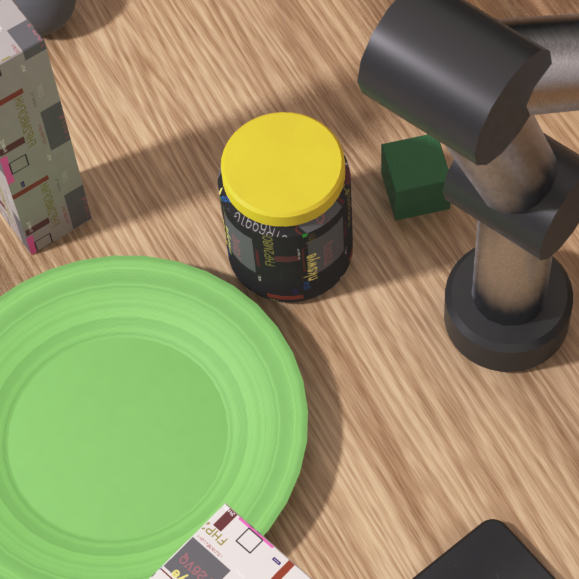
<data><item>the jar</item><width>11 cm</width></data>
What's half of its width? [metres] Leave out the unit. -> 0.055
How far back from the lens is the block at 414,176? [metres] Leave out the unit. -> 1.752
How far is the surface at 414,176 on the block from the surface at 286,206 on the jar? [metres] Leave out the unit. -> 0.174
